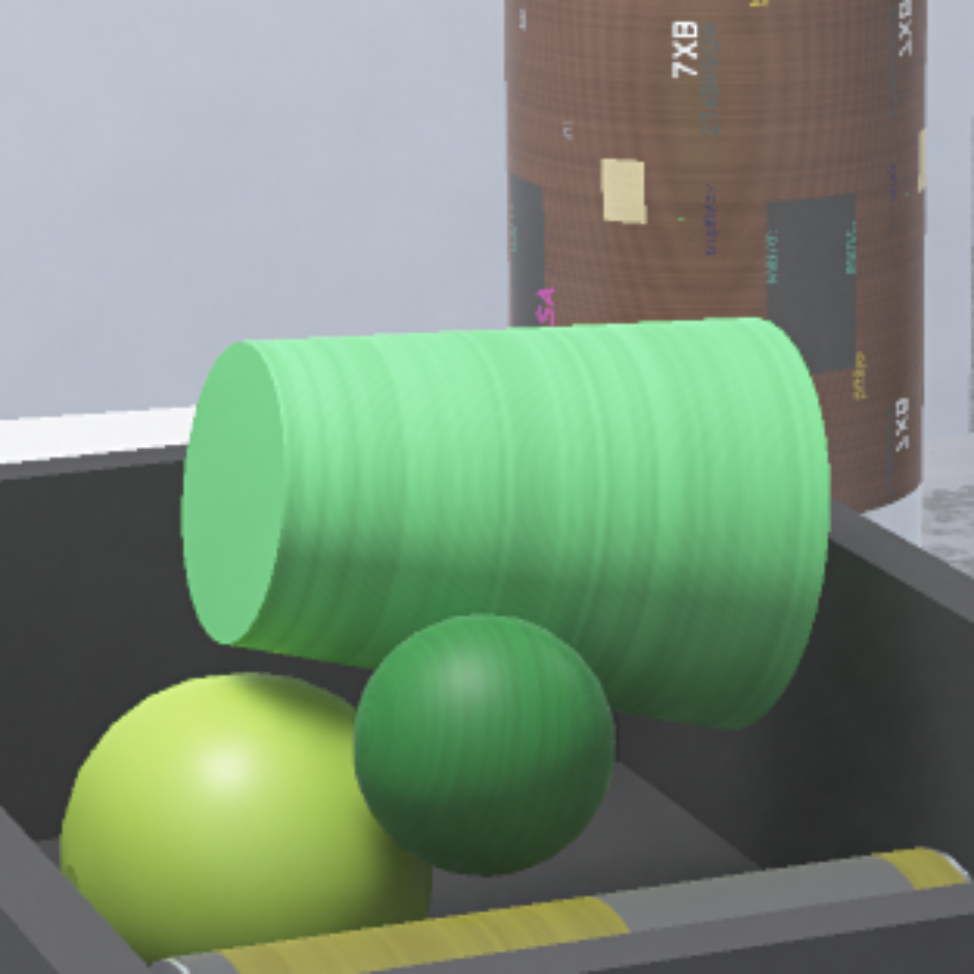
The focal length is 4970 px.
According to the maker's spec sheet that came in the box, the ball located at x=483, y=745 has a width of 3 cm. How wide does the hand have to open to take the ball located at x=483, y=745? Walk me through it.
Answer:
Real size = 3.0 cm (given)
So the width is 3.0 cm.
